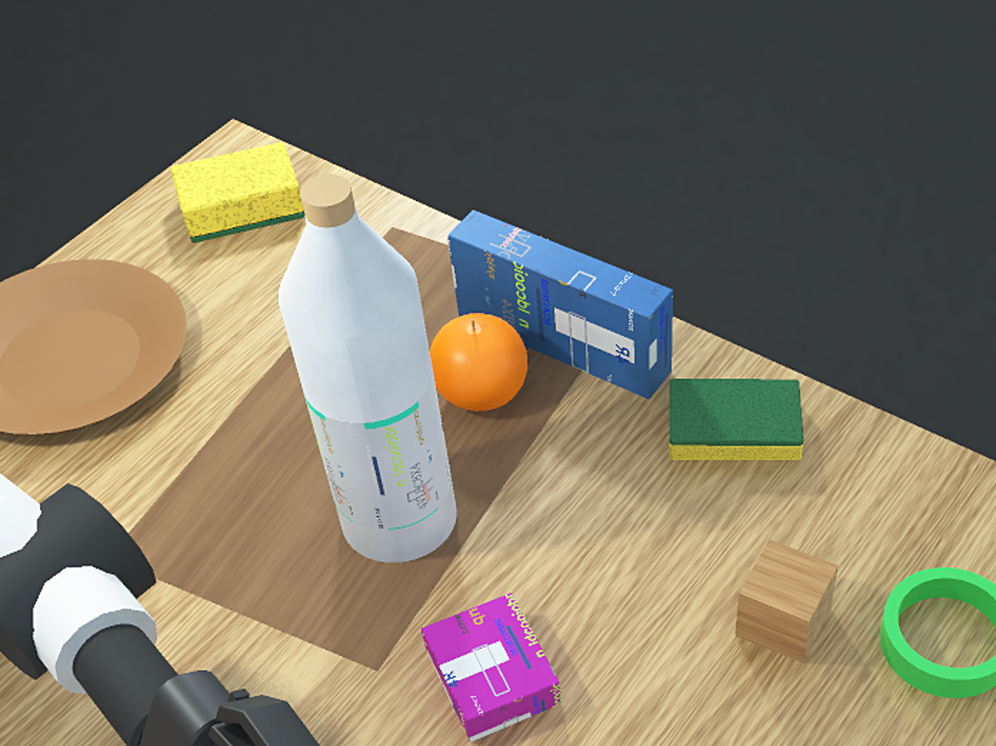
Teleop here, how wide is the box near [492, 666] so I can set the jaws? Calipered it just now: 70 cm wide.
That 70 cm doesn't fit this picture. I'd estimate 70 millimeters.
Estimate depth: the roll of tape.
1026 millimeters.
